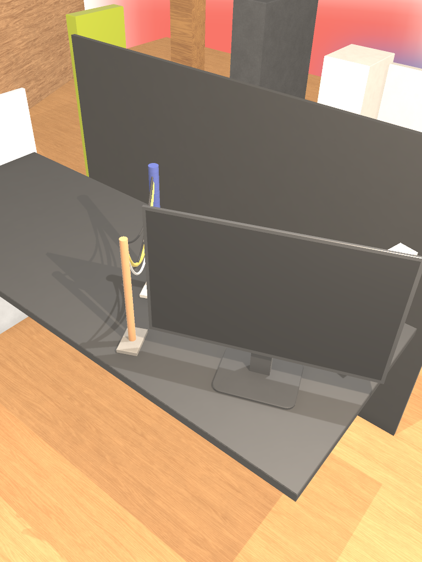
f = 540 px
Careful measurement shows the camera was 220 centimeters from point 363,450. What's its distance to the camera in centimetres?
220
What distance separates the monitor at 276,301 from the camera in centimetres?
122
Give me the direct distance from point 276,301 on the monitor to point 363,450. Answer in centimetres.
126
